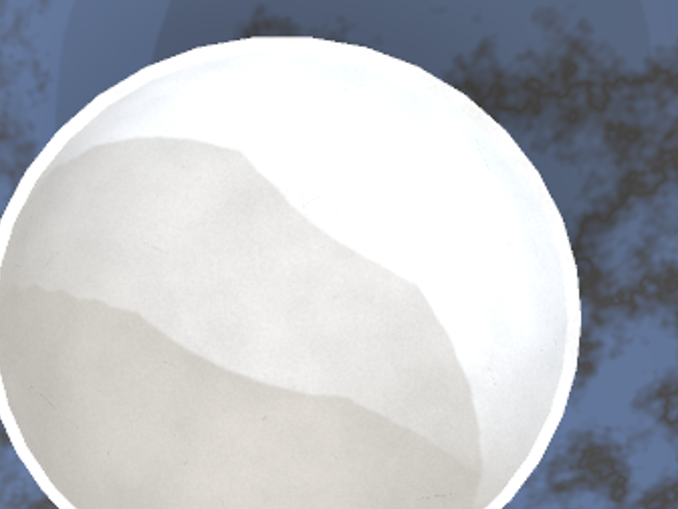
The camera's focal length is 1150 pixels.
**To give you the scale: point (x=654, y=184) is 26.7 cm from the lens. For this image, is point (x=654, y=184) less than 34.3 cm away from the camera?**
yes

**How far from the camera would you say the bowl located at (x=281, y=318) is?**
26.6 cm

